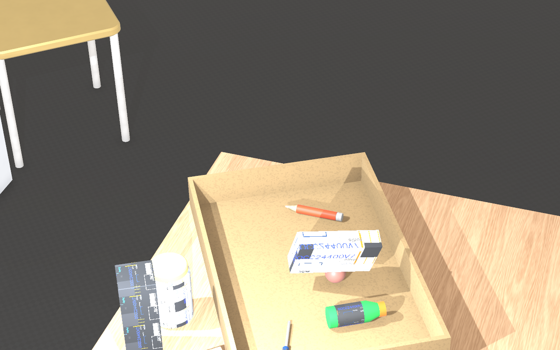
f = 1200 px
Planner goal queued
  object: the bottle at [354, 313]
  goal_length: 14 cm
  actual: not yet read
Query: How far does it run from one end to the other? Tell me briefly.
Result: Along its longest axis, the bottle at [354, 313] measures 12 cm.
